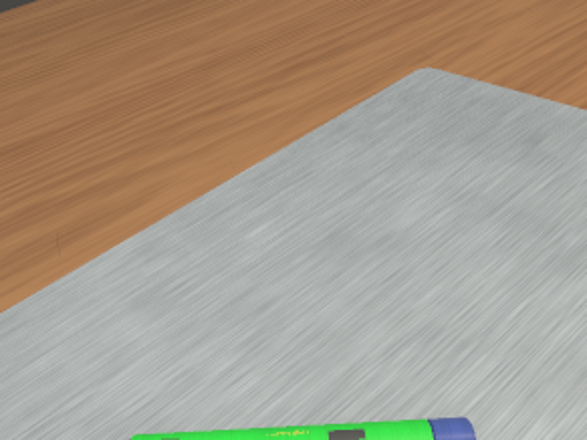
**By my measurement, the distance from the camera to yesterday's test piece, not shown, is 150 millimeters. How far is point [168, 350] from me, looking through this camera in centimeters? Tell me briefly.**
Depth: 29.1 centimeters.

